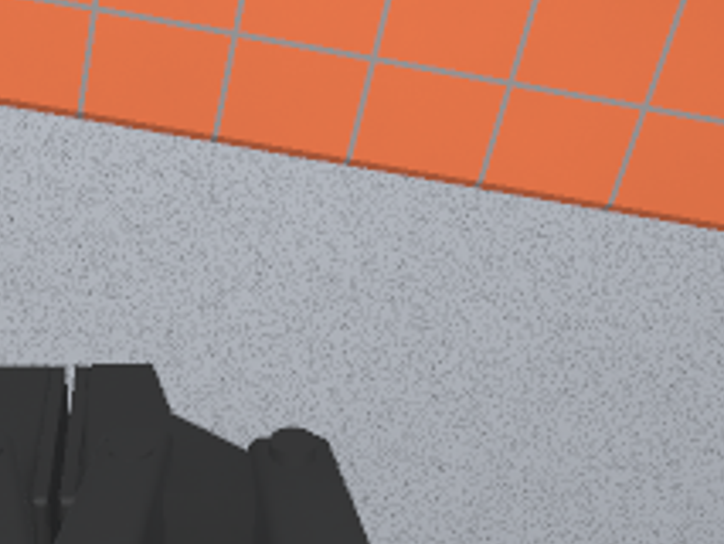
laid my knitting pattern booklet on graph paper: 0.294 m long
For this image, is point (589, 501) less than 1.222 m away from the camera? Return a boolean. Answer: true
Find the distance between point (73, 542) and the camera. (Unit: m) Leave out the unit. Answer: 0.09
